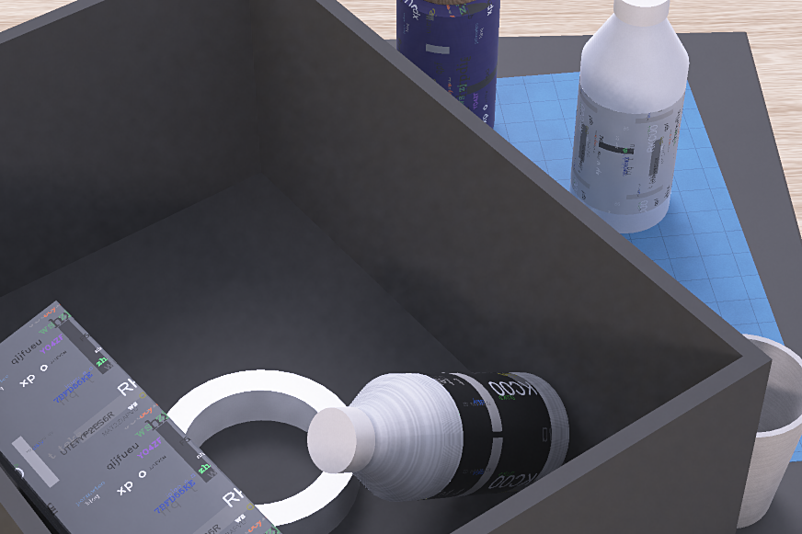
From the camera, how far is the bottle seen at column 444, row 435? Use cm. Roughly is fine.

85 cm

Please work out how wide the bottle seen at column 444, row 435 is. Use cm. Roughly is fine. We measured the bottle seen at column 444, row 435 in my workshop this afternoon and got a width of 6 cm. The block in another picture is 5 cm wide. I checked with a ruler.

6 cm

